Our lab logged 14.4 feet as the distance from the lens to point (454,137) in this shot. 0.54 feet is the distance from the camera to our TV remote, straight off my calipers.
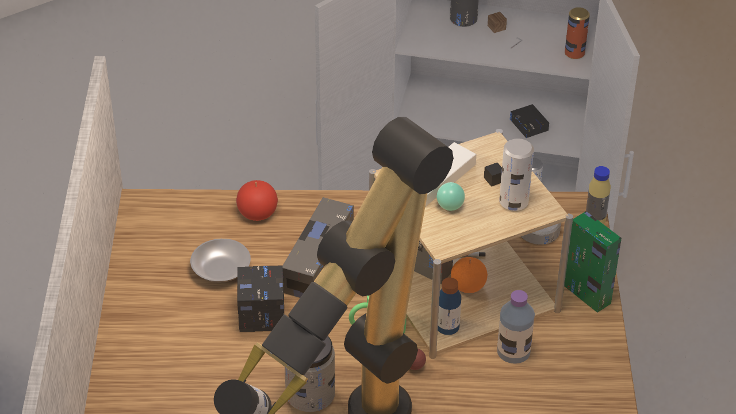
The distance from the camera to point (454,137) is 14.4 feet.
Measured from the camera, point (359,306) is 9.7 feet away.
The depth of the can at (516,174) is 9.3 feet.
